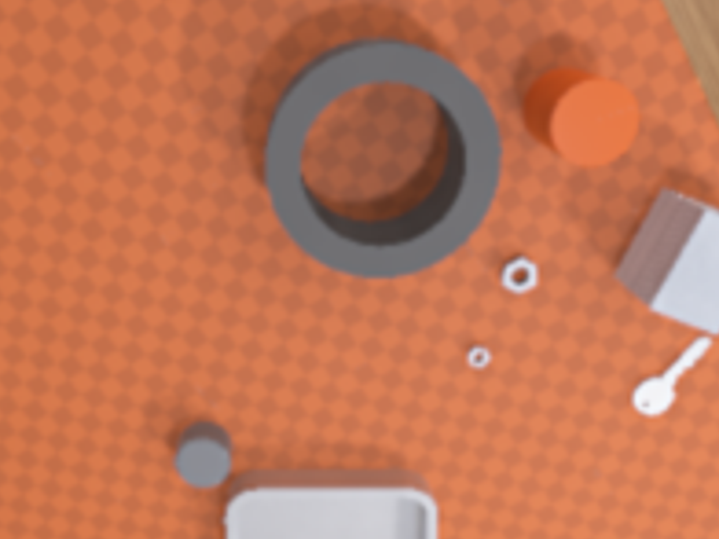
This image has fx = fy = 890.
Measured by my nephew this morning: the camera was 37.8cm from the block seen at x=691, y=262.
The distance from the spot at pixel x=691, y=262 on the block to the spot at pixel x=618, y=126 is 6.6cm.
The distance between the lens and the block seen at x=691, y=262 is 37.8cm.
